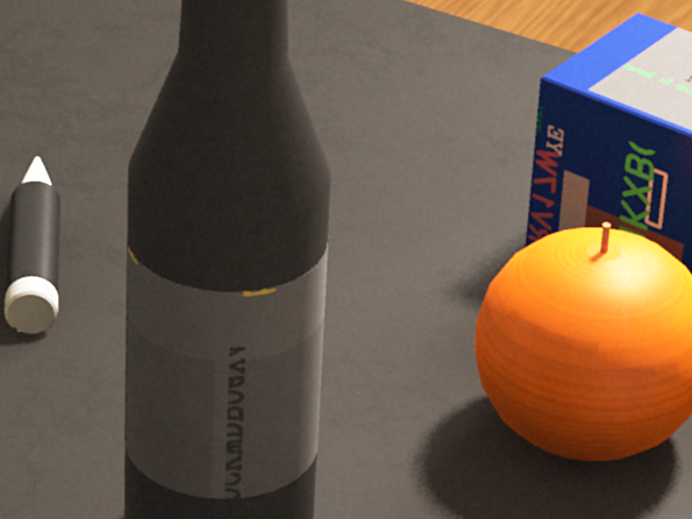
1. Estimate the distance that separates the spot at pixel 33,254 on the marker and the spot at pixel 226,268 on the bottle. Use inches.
8.2
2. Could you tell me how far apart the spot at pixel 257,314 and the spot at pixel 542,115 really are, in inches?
9
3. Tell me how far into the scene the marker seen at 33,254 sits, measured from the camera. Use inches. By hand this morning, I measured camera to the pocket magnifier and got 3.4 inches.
44.3
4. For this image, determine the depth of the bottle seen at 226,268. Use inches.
36.7
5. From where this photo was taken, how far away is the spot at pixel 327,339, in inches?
44.2
